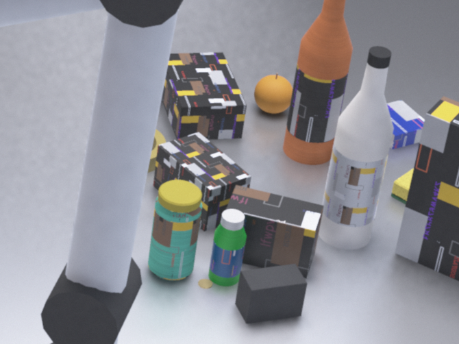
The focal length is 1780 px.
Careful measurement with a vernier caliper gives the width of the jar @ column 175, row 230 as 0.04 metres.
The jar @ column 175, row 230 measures 0.04 metres across.
